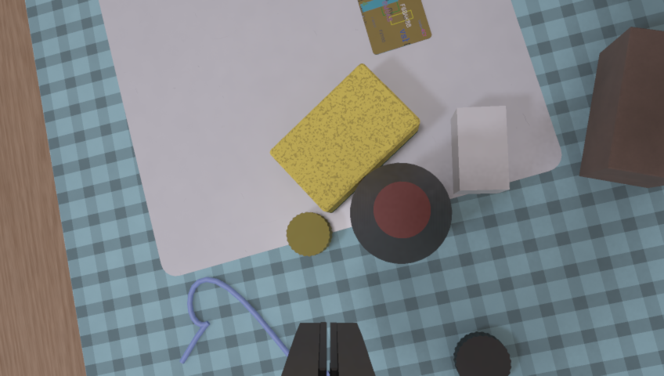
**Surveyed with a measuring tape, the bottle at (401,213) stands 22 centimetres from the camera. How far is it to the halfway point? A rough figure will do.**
11 centimetres.

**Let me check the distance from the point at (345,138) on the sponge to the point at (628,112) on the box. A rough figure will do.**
About 17 centimetres.

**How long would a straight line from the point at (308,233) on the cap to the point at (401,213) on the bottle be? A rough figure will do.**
About 14 centimetres.

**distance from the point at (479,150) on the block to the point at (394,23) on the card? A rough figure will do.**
About 12 centimetres.

